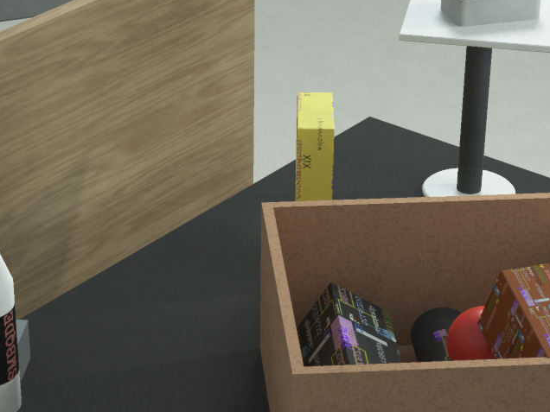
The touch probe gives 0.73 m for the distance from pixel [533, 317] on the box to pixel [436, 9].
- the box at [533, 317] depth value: 1.94 m
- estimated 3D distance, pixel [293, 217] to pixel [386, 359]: 0.21 m
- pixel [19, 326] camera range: 2.24 m
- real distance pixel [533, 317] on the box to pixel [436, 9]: 0.73 m
